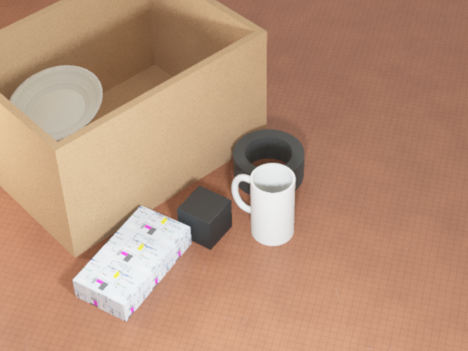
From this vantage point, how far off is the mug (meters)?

1.47

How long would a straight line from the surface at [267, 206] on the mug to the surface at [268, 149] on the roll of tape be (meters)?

0.2

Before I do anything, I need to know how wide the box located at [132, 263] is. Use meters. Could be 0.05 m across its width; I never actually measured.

0.1

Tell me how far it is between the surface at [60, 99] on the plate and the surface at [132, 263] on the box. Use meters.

0.33

